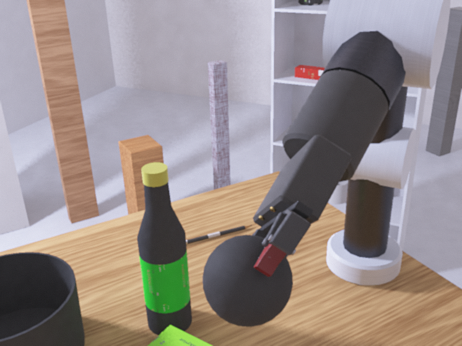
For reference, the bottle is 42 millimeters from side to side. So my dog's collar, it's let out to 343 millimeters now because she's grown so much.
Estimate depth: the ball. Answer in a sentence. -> The camera is 259 millimeters from the ball.
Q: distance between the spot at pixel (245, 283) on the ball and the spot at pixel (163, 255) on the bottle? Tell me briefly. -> 212 millimeters
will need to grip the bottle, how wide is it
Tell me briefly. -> Based on your figure, 42 millimeters.
